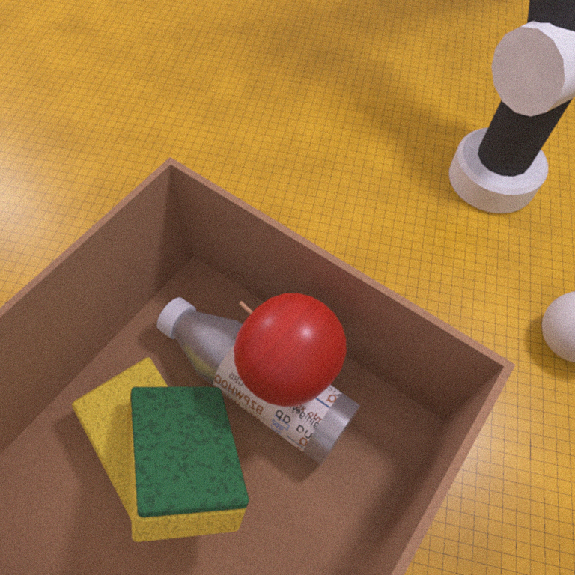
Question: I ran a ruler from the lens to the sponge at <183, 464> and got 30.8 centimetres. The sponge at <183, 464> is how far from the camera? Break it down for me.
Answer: Depth = 30.8 cm (as stated)
So the depth is 30.8 cm.
